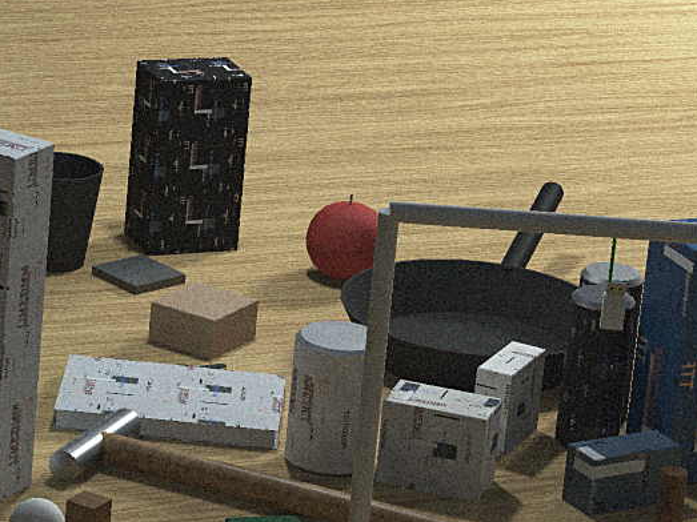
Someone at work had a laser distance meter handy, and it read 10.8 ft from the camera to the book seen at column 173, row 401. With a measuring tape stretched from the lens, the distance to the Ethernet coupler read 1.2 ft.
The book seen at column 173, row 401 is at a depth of 10.8 ft.
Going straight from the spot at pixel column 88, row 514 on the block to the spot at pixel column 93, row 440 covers 0.4 ft.
